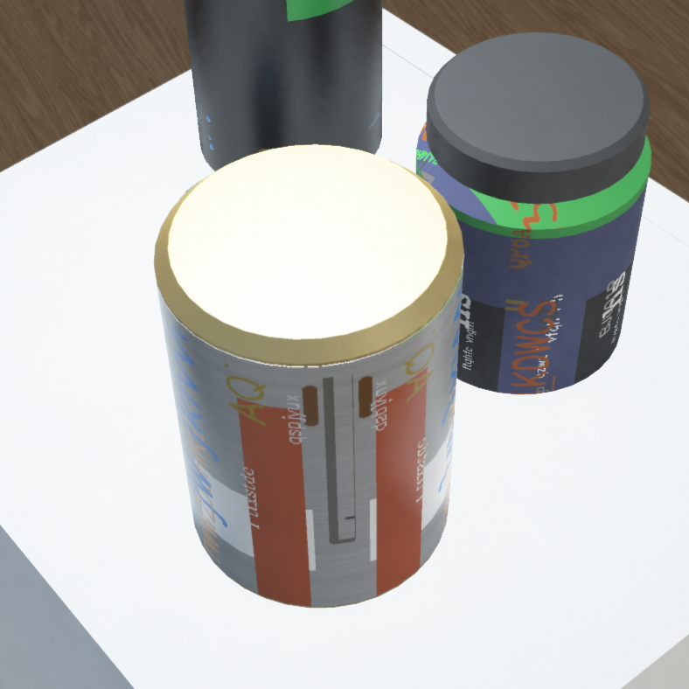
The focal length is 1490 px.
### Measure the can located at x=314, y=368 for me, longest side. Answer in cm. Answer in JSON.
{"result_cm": 12.5}

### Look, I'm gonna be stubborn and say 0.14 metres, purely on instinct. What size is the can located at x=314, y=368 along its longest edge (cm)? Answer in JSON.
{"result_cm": 12.5}

